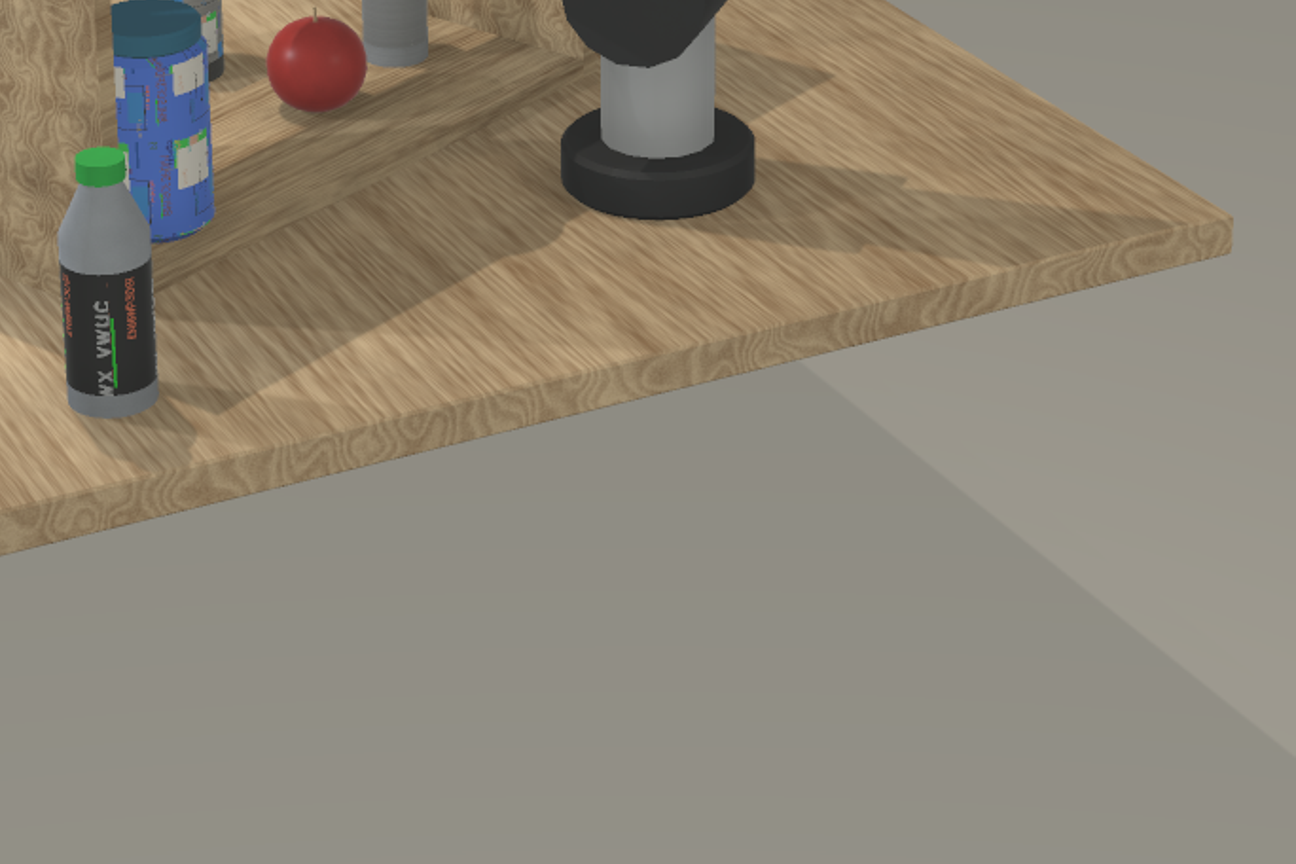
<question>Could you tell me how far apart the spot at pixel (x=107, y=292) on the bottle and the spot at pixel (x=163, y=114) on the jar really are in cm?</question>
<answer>22 cm</answer>
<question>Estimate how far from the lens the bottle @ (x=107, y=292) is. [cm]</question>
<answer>232 cm</answer>
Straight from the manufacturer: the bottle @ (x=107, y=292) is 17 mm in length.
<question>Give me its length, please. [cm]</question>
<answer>17 mm can't be right. It looks like about 17 cm.</answer>
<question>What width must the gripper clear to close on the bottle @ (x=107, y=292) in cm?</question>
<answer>5 cm</answer>
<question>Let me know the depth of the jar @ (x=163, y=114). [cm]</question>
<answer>251 cm</answer>
